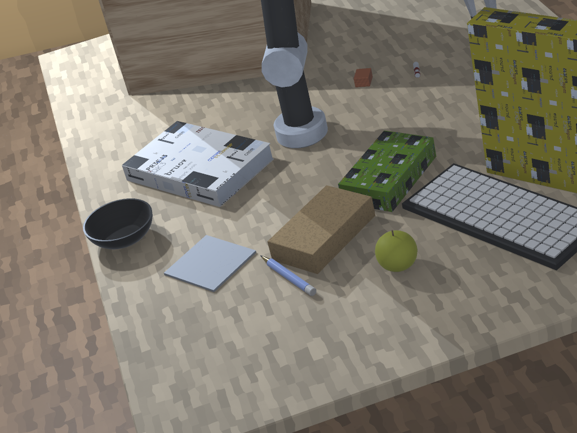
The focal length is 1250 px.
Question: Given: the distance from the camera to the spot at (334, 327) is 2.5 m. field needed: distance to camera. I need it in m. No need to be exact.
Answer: 2.5 m

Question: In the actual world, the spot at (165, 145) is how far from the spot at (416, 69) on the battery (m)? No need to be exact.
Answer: 0.7 m

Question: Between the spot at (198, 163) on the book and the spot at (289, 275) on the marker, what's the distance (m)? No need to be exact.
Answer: 0.5 m

